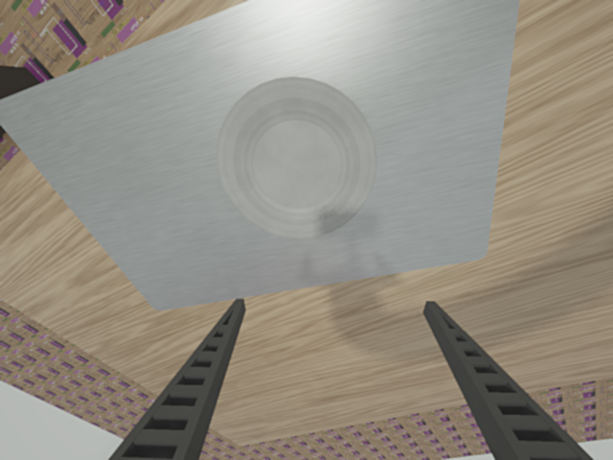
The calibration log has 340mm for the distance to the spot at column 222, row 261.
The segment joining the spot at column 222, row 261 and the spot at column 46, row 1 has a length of 1091mm.
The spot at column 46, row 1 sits 737mm from the camera.
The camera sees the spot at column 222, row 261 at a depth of 340mm.
